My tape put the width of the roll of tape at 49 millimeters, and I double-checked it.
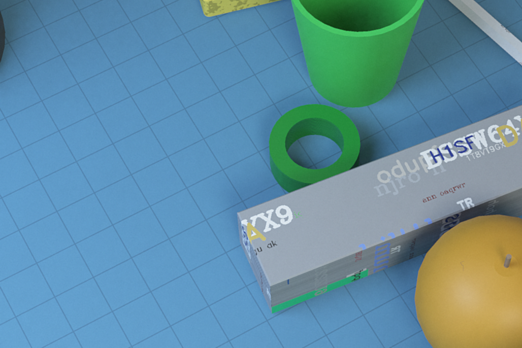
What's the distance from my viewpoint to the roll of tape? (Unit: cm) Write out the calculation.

True size = 4.9 cm (your figure)
Edges: (270, 158), (355, 126)
Size in the image = √((355 - 270)² + (158 - 126)²) = 91 px
Focal length ≈ 1450 px
Depth = focal length · true size / size in the image = 1450 · 4.9 / 91 = 78.1 cm
